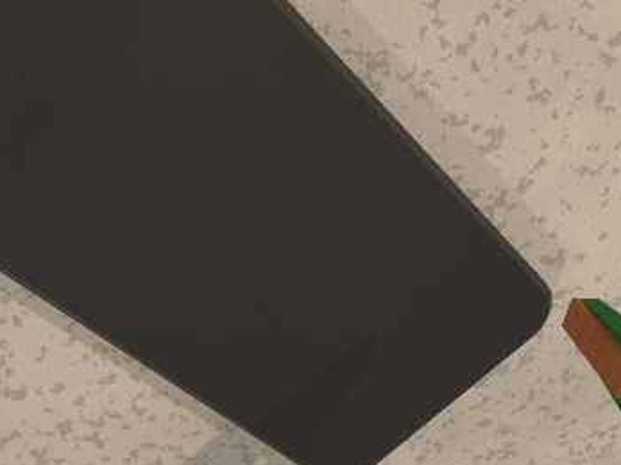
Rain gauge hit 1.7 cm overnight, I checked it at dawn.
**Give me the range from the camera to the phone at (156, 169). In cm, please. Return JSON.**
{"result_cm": 10.4}

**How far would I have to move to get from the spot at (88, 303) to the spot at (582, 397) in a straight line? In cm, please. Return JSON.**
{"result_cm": 13.6}

